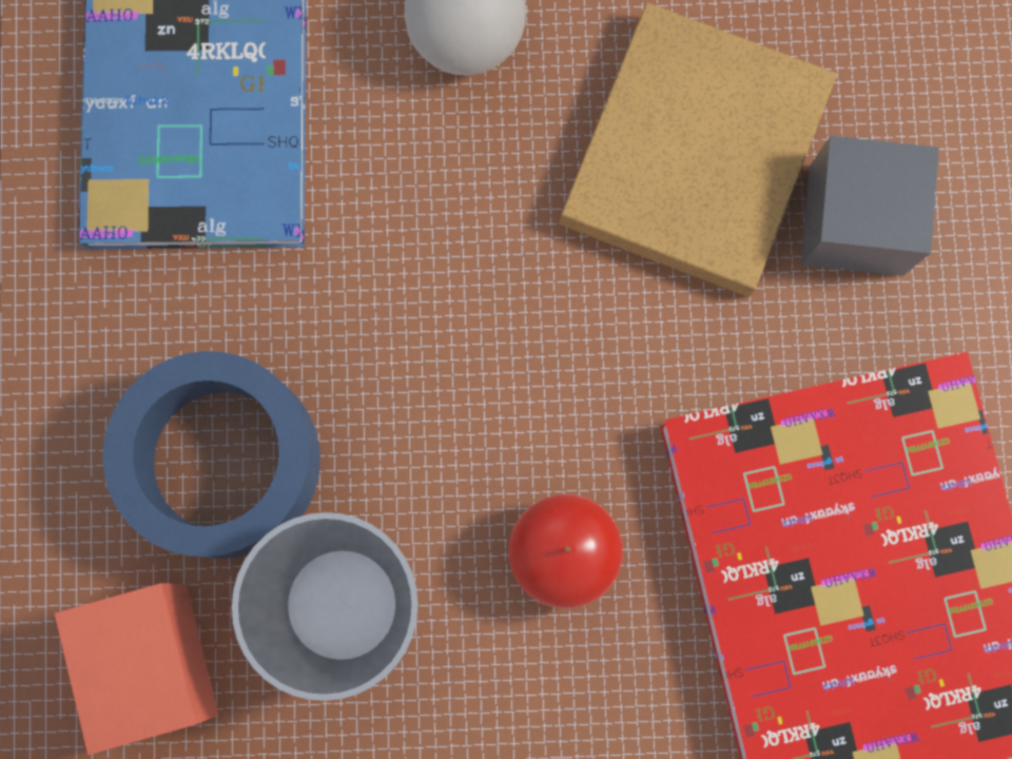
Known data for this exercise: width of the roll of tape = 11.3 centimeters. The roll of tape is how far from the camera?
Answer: 84.6 centimeters
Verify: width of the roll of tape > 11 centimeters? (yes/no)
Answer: yes
